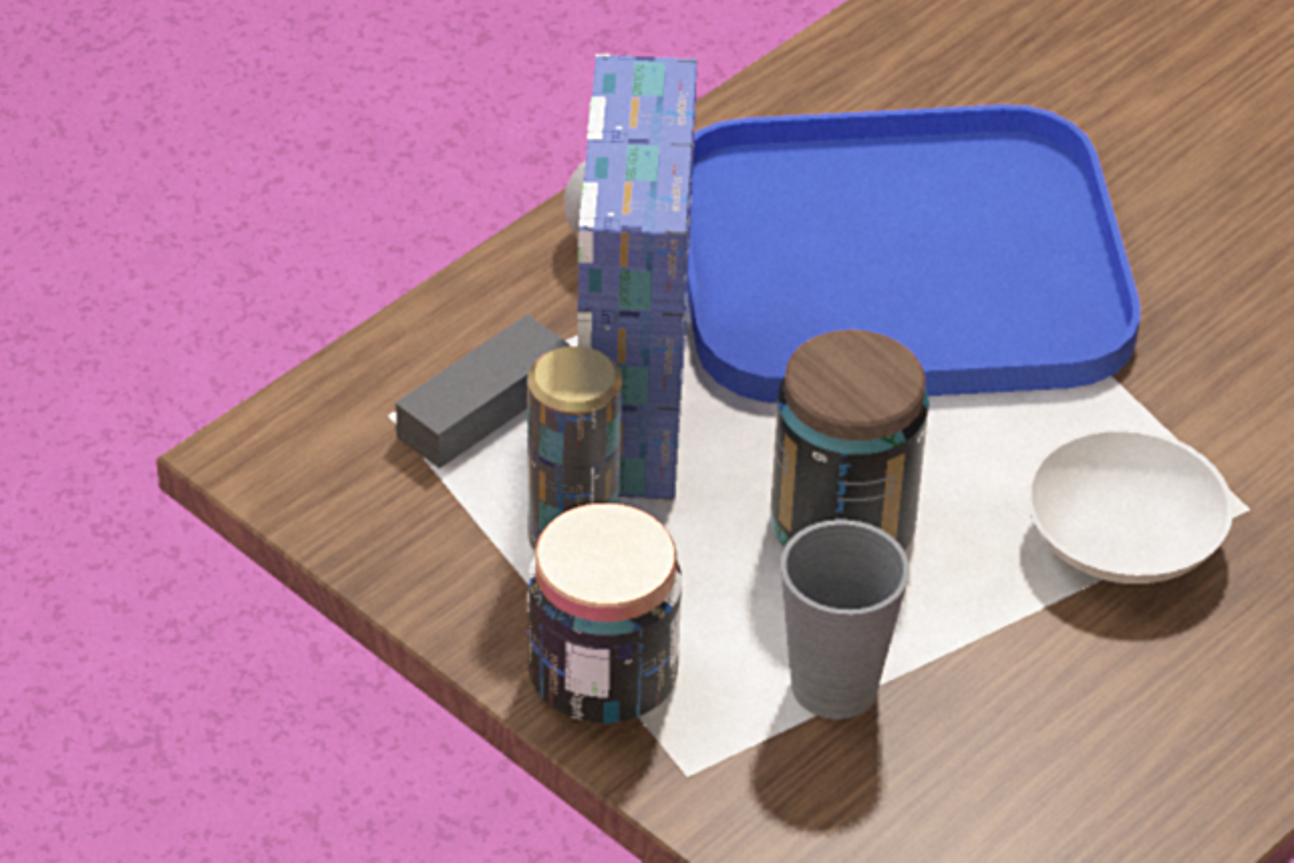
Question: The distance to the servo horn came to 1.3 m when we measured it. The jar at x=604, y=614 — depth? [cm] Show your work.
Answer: Actual size: about 8.1 cm
Edges: (530, 613), (679, 613)
Size in pixels = 679 - 530 = 149 px
Focal length: about 3760 px
Distance = focal length * actual size / size in pixels = 3760 * 8.1 / 149 = 204.4 cm
